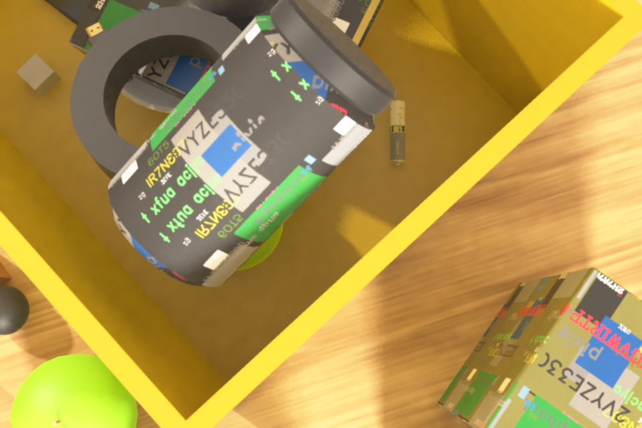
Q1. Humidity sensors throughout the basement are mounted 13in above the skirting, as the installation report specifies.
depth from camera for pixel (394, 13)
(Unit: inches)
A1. 25.9in

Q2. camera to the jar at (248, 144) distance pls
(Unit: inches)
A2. 16.5in

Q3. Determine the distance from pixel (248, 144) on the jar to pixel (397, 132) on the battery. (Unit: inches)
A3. 9.3in

